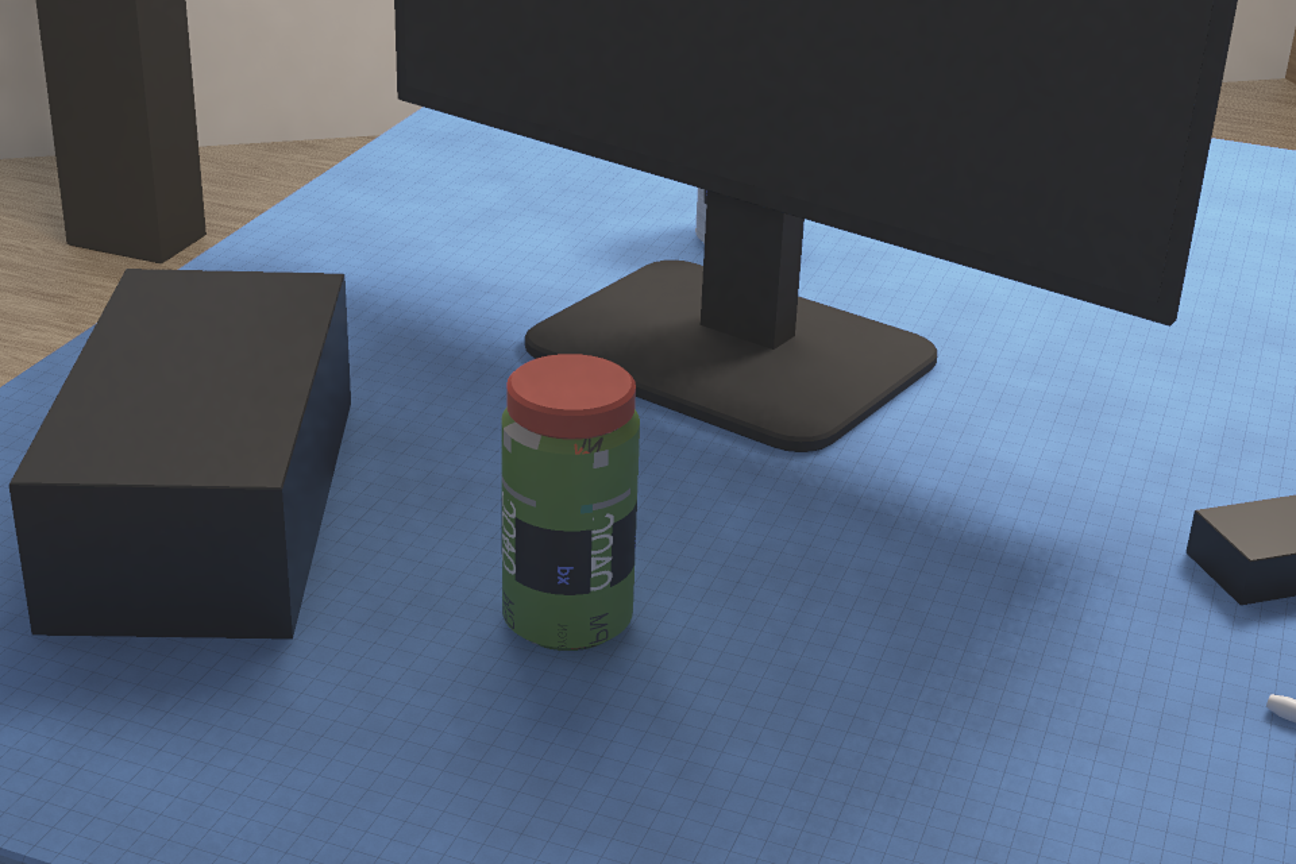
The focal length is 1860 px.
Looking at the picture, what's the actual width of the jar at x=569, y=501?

Around 61 millimetres

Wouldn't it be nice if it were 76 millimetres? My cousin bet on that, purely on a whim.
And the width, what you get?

Around 61 millimetres

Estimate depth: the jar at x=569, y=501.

Around 833 millimetres

